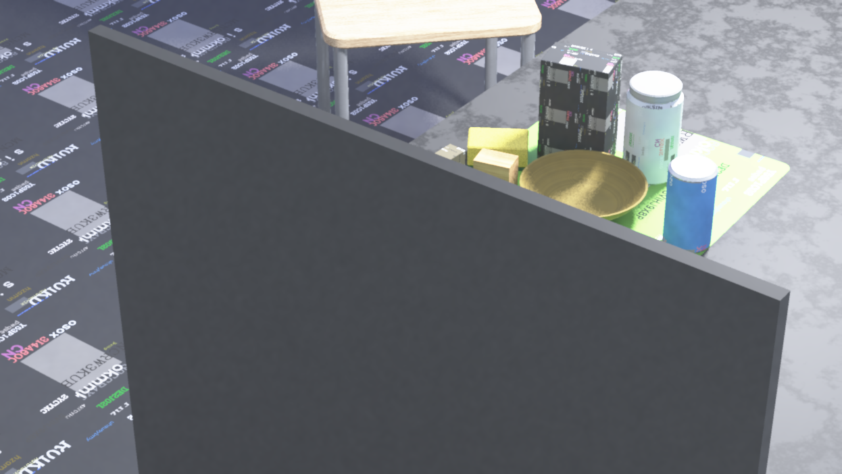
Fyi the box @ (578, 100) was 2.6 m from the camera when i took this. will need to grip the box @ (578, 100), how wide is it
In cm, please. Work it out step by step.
Depth: about 260.0 cm (your figure)
Opposite edges: (539, 100), (619, 103)
Span in pixels = sqrt((619 - 539)^2 + (103 - 100)^2) = 80 px
Focal length: about 1840 px
Physical span = depth * span in pixels / focal length = 260.0 * 80 / 1840 = 11.3 cm
